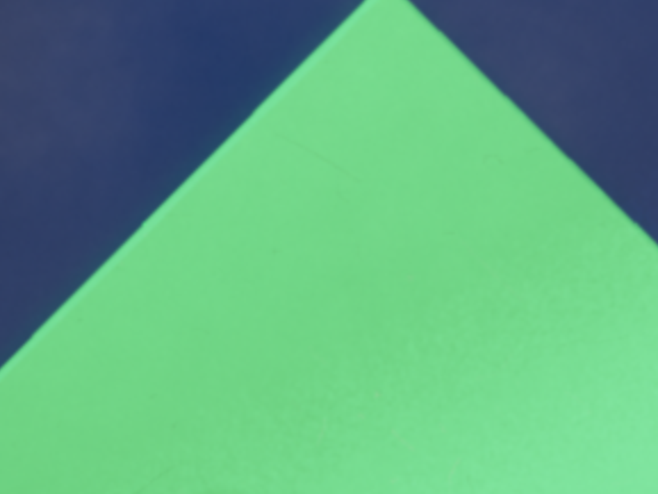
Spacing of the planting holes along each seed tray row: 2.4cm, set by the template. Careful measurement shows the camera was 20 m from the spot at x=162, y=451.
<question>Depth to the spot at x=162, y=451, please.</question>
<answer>Roughly 19.7cm. The 20 m figure must have the wrong number or unit.</answer>
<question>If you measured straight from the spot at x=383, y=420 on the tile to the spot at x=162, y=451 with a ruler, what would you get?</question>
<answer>3.4cm</answer>
